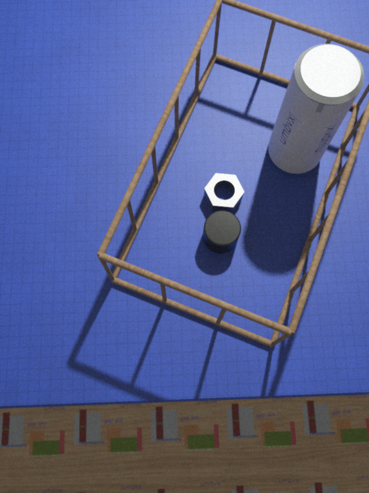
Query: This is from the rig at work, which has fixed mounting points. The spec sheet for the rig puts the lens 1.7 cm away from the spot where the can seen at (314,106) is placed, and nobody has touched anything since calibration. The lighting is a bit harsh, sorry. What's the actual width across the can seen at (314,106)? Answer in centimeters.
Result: 5.1 cm wide.
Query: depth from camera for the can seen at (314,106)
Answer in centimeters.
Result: It looks closer to 41 cm, so I'd double-check that 1.7 cm.
